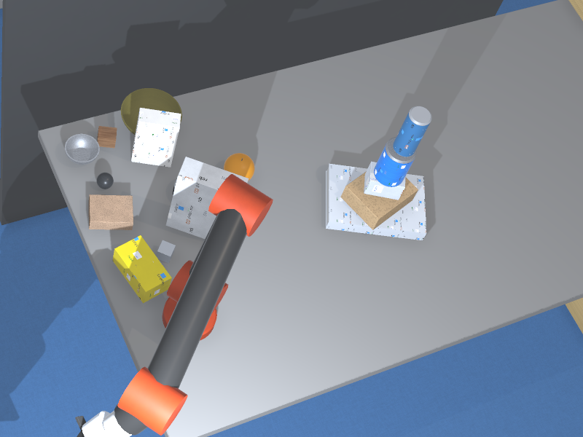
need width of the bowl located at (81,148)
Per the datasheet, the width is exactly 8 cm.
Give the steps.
Real span ≈ 8.0 cm (your figure)
So the width is 8.0 cm.
